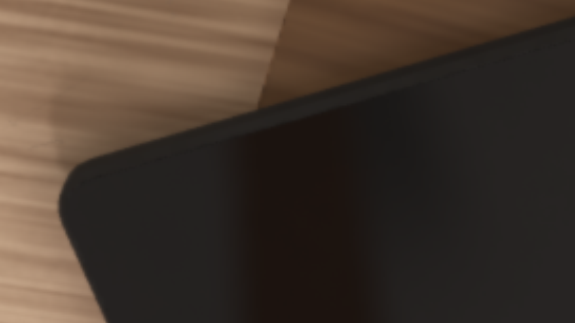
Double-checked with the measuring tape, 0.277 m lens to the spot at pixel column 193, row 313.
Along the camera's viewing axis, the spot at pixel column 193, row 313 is 0.277 m out.
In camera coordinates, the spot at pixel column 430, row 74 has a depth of 0.251 m.
